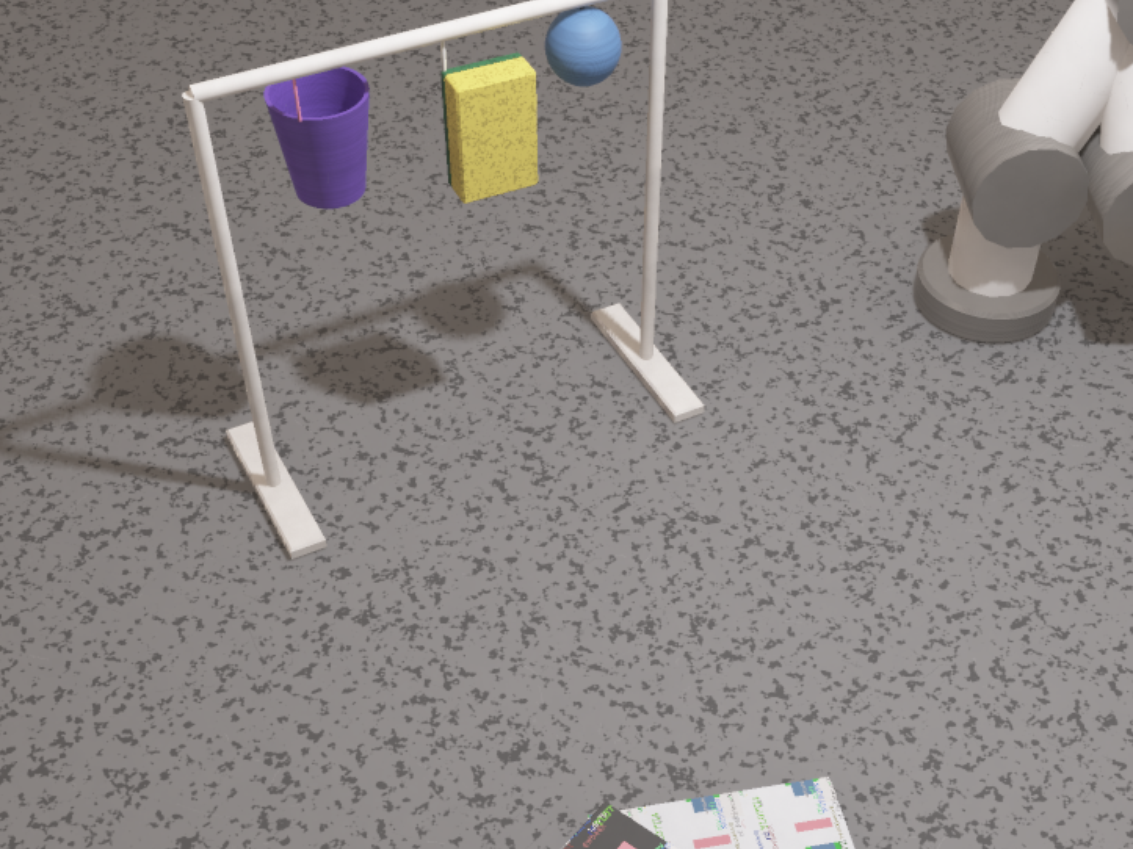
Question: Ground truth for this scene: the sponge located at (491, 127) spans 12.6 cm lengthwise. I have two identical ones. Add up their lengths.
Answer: That comes to 25.2 cm.

